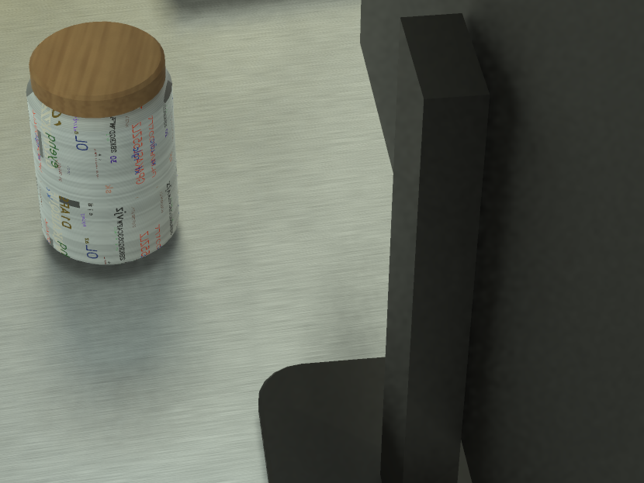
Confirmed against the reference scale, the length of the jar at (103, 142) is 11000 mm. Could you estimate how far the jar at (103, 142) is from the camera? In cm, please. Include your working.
11000 mm can't be right, so I'll go by the picture.
Physical span ≈ 13.6 cm
Edge pixels: (91, 22), (118, 263)
Apparent span = √((118 − 91)² + (263 − 22)²) = 243 px
Focal length ≈ 1800 px
Depth = focal length × physical span ÷ apparent span = 1800 × 13.6 ÷ 243 = 100.7 cm
